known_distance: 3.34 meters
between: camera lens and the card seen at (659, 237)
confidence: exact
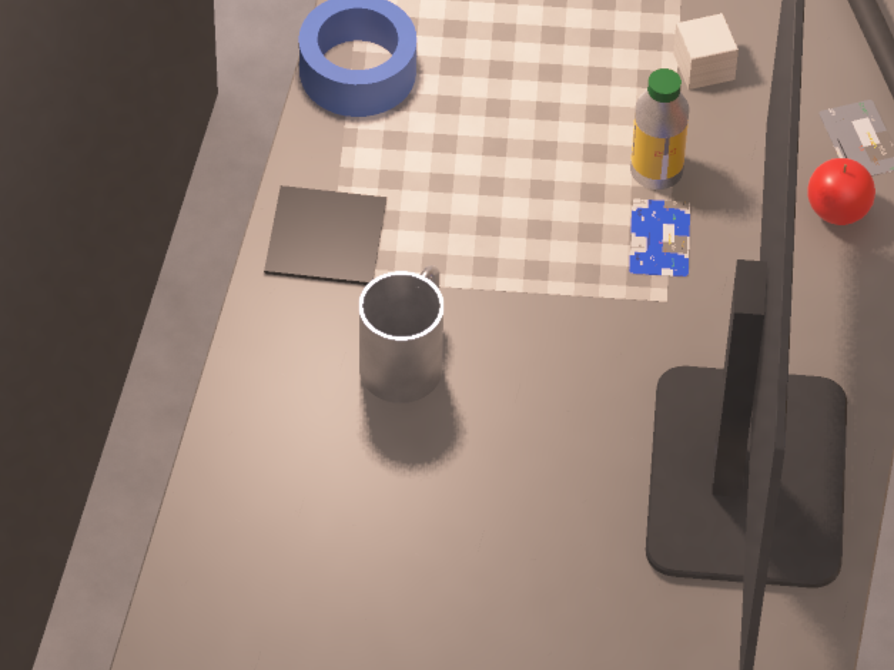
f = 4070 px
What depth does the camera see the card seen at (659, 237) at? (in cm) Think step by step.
Distance ~ 334.0 cm, as given
So the depth is 334.0 cm.
